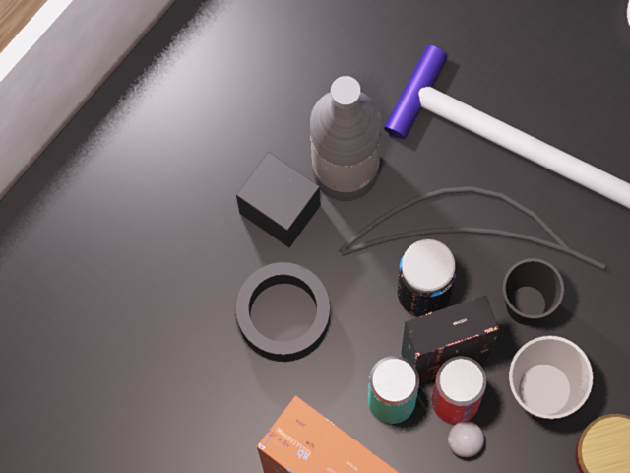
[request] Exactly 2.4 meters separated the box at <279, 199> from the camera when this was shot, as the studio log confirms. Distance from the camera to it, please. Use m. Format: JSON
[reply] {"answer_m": 2.4}
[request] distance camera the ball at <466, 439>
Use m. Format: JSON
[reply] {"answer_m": 2.4}
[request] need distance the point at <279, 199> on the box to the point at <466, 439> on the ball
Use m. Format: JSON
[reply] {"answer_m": 0.3}
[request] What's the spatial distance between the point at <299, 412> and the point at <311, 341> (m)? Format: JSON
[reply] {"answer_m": 0.2}
